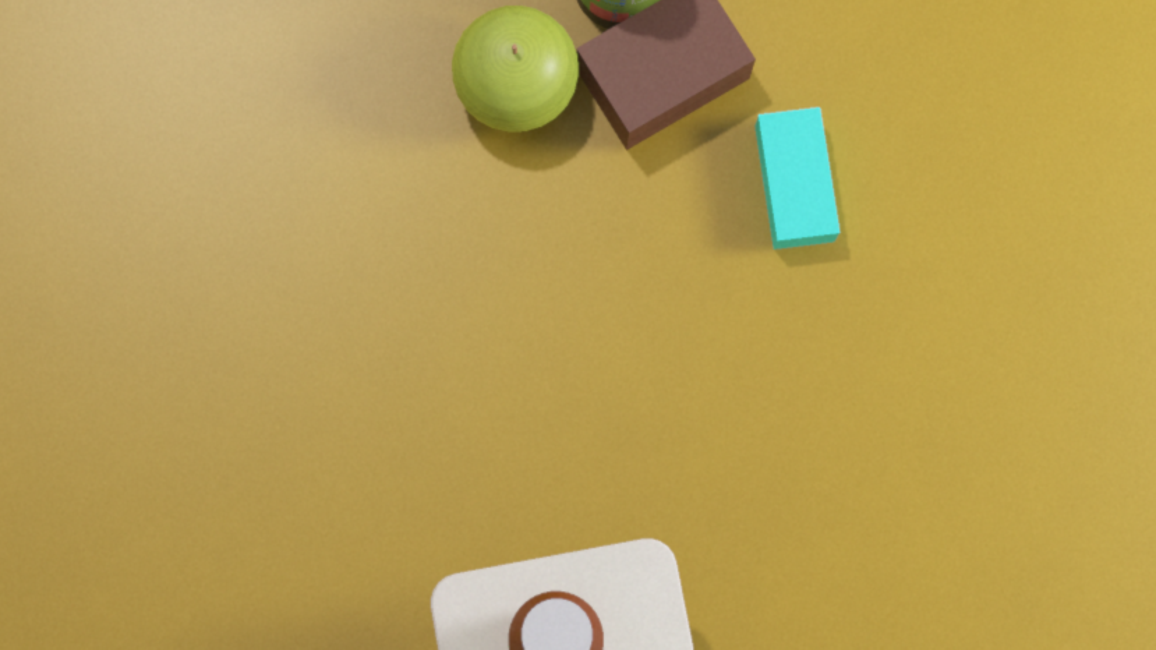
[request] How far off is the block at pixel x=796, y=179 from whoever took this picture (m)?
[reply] 1.27 m
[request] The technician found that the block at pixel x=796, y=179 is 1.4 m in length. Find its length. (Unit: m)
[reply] About 0.07 m, going by the photo. Is 1.4 m a typo?
